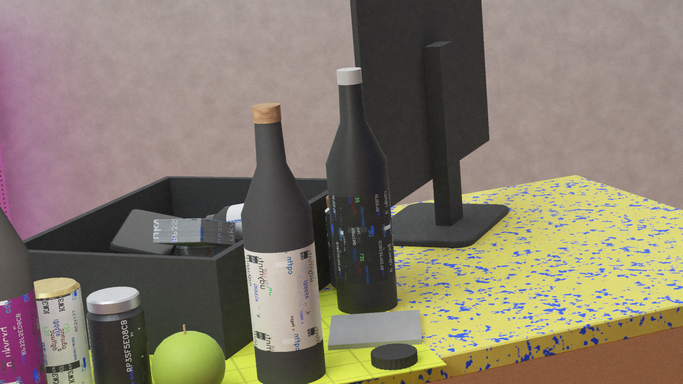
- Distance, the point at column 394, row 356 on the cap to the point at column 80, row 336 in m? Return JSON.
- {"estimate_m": 0.34}
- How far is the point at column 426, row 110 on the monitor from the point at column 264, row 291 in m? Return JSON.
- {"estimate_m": 0.63}
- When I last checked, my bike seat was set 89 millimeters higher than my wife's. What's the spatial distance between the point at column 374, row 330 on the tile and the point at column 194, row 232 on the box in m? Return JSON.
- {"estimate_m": 0.26}
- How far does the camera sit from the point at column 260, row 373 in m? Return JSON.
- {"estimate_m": 1.46}
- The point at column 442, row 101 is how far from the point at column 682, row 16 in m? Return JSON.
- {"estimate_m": 2.78}
